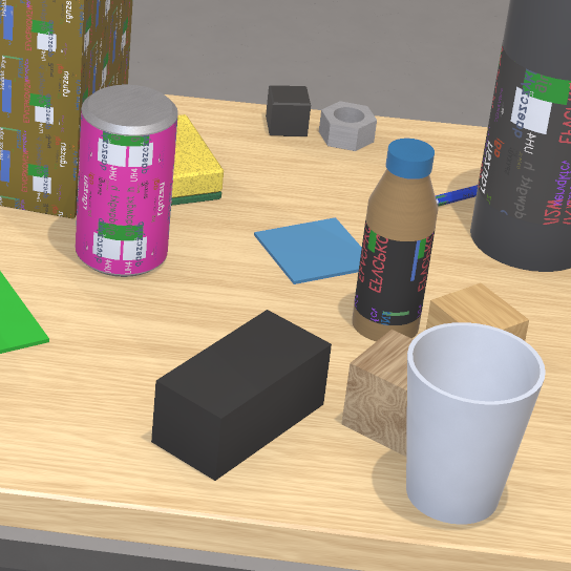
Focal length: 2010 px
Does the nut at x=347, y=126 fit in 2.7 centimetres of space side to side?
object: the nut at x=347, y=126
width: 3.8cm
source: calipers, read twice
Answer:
no
